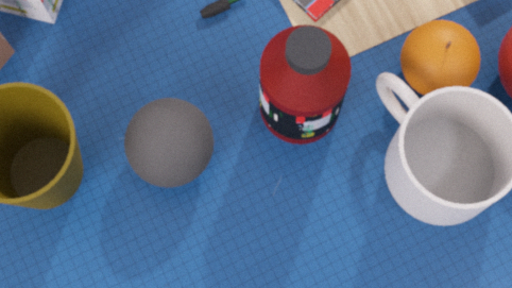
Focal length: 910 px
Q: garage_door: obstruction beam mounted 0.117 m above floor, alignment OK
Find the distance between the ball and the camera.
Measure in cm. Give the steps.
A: Real size ≈ 6.4 cm
Endpoints: (138, 173), (200, 111)
Size in pixels = √((200 − 138)² + (173 − 111)²) = 88 px
Distance = focal length × real size ÷ size in pixels = 910 × 6.4 ÷ 88 = 66.2 cm
